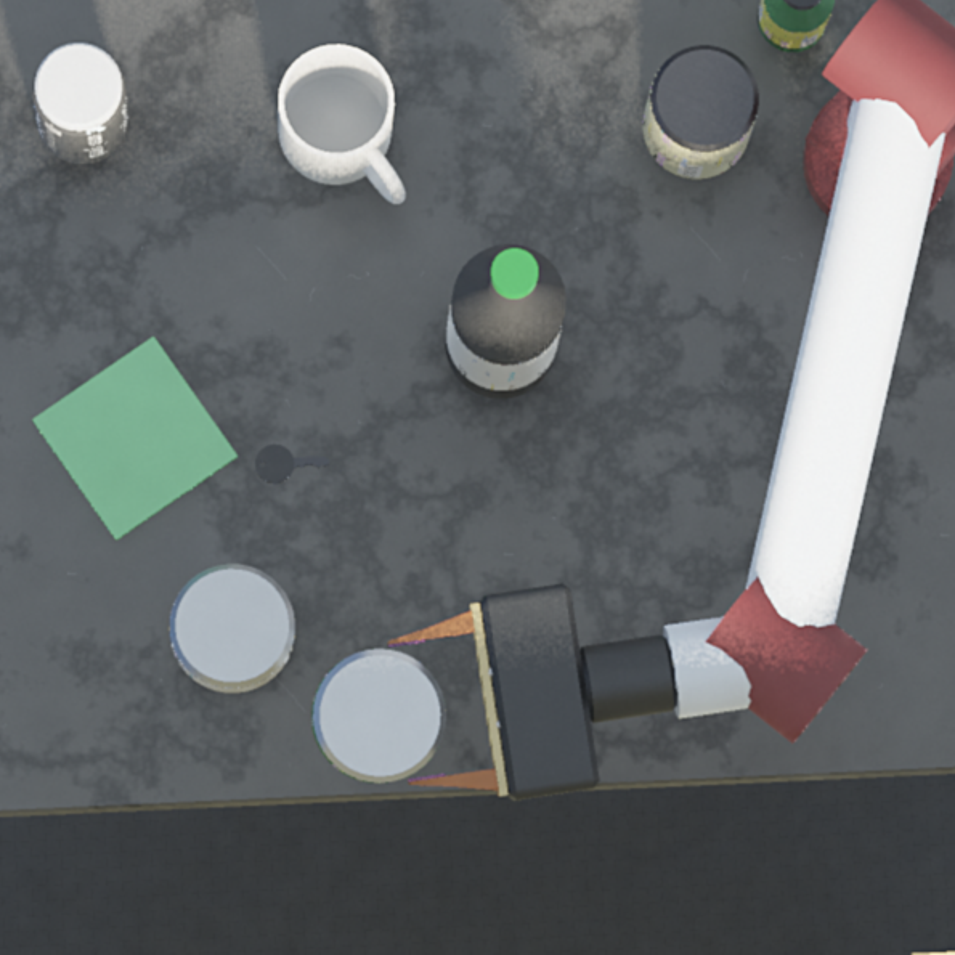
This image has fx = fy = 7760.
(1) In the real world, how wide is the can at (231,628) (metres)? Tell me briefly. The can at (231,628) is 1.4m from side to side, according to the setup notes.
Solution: It looks closer to 0.08m, so I'd double-check that 1.4m.
